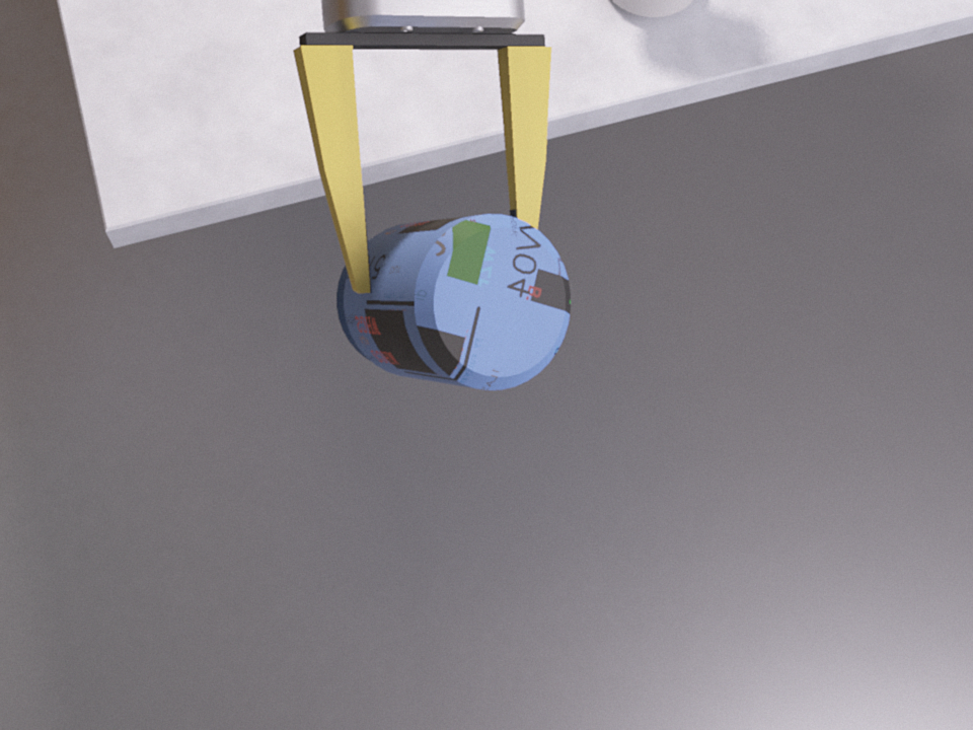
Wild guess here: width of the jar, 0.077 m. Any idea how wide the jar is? 0.069 m
